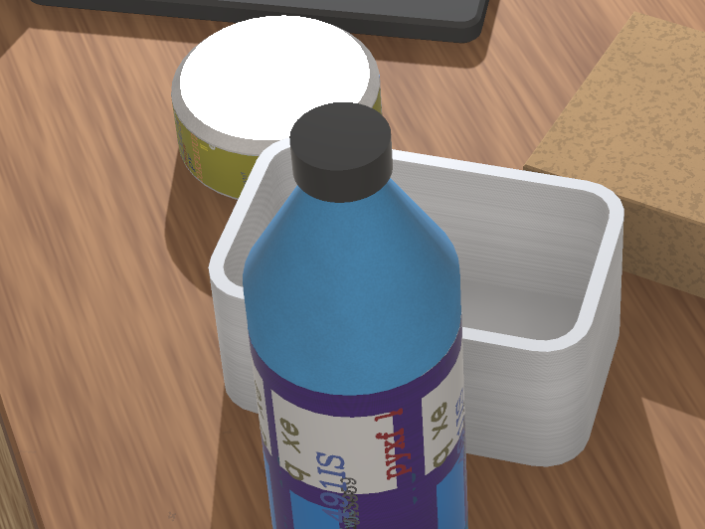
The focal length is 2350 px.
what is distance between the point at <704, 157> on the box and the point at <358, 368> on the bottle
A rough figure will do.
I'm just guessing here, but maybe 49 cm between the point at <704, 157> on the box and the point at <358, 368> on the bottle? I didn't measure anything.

Around 24 cm, point to point.

